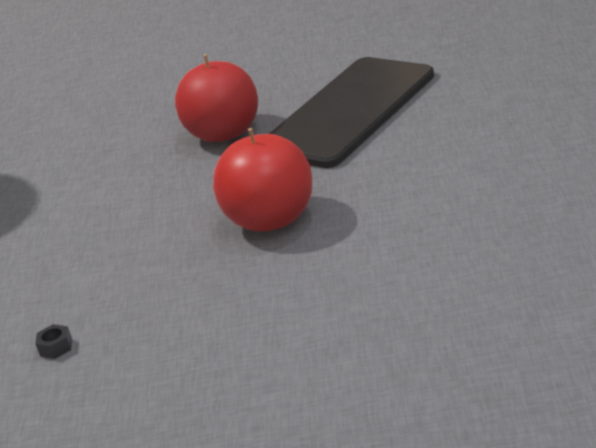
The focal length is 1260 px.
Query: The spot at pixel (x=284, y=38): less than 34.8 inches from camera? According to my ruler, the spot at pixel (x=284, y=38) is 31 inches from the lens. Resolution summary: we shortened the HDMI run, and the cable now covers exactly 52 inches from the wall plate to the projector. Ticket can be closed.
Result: Yes.
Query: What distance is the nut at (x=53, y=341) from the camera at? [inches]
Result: 21.6 inches.
